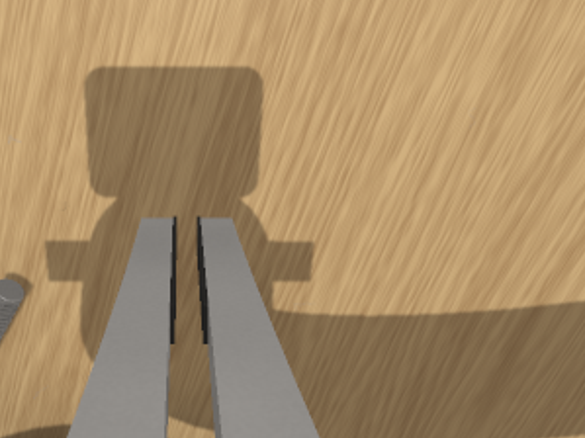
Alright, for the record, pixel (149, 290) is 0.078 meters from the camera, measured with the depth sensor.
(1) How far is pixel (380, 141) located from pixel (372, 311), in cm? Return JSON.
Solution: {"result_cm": 6.2}
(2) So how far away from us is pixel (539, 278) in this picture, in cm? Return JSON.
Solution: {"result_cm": 21}
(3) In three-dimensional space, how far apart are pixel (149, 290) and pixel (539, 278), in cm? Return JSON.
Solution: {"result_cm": 16.4}
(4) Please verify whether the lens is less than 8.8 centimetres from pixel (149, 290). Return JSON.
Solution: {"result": true}
